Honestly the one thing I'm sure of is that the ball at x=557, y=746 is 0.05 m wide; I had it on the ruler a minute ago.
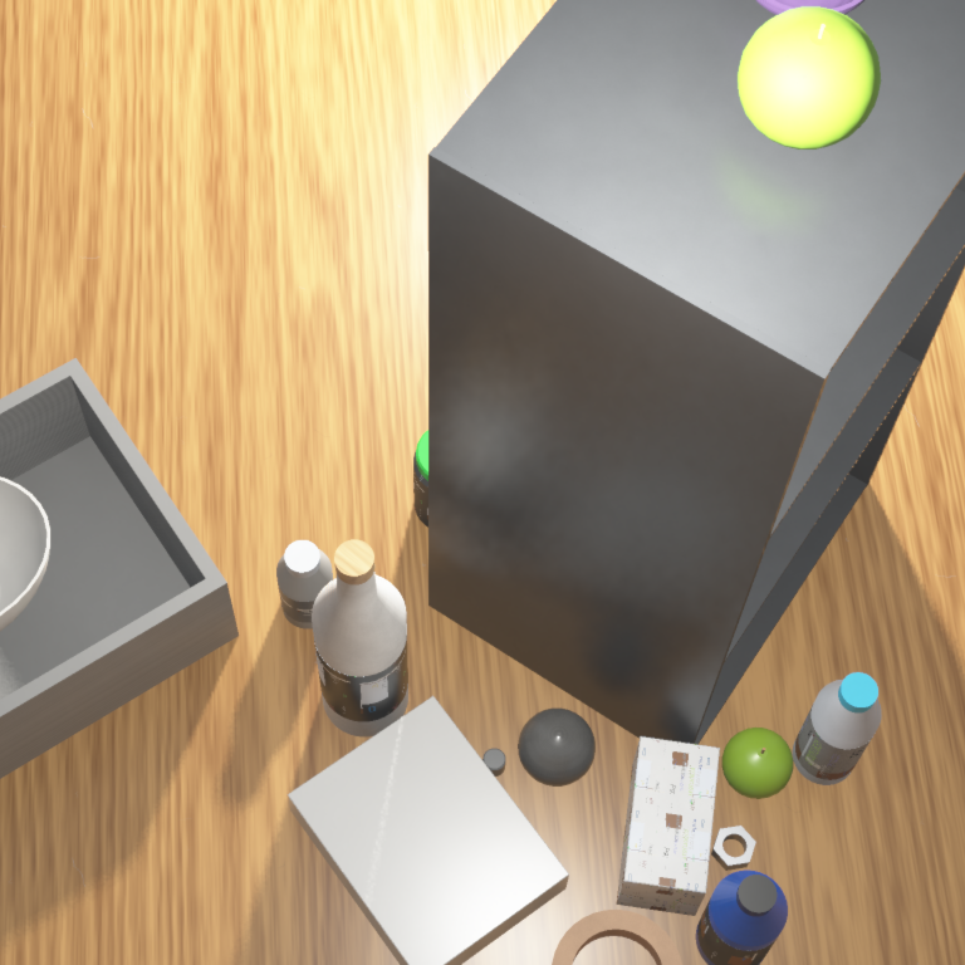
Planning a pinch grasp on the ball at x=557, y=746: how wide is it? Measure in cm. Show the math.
Actual span = 5.0 cm (your figure)
No estimate is needed, so the answer is 5.0 cm.
